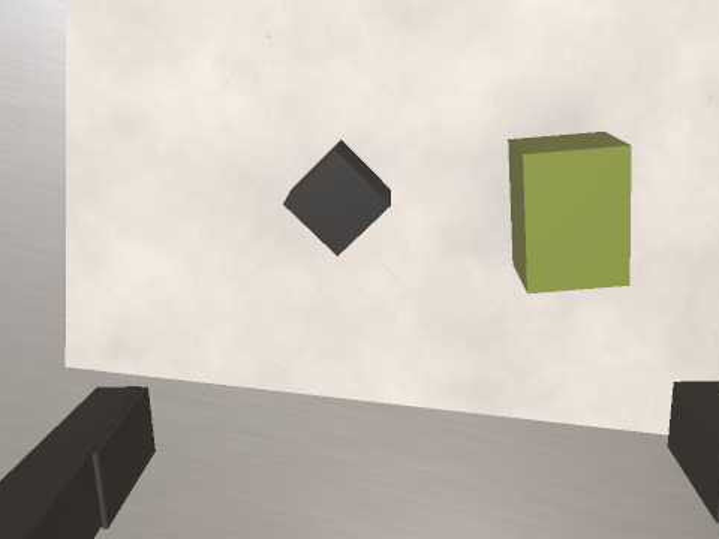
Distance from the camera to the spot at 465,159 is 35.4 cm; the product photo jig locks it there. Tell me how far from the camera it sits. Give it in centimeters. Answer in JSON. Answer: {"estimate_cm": 35.4}
